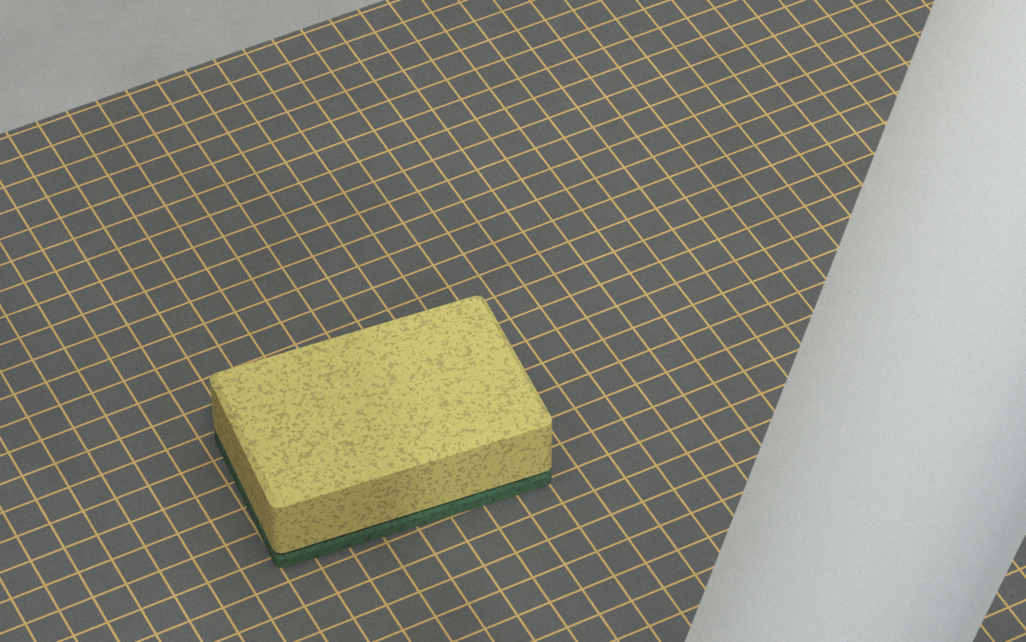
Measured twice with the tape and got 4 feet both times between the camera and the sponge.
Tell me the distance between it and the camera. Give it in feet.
4

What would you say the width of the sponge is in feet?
0.2

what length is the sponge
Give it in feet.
0.3

